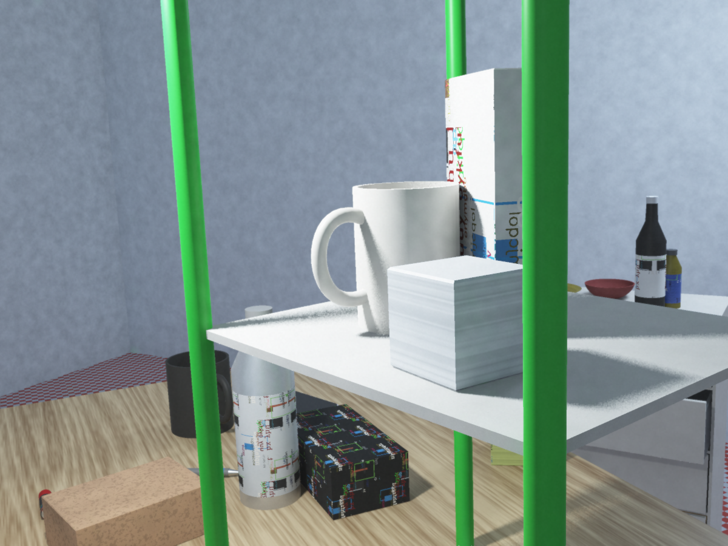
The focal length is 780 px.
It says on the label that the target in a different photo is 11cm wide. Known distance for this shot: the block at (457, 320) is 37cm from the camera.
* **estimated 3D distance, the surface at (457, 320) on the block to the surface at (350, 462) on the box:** 45cm
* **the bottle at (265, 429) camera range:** 80cm
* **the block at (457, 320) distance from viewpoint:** 37cm
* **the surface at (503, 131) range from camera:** 45cm
